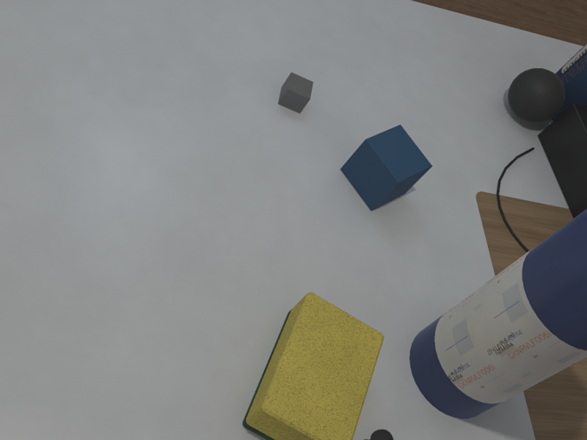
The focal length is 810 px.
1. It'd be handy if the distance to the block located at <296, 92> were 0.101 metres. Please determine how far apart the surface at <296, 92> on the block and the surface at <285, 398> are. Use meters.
0.318 metres
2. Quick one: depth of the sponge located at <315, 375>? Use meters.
0.612 metres
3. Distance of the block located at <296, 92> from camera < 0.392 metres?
no
